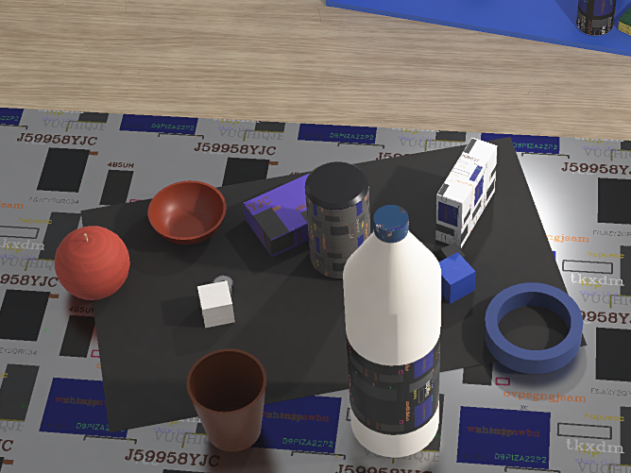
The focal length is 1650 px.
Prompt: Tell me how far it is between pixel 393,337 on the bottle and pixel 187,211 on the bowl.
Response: 0.44 metres.

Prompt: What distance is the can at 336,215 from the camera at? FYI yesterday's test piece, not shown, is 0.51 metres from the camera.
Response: 1.68 metres.

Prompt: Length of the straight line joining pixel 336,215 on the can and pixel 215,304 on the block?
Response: 0.16 metres.

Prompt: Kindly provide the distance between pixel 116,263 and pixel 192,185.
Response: 0.15 metres.

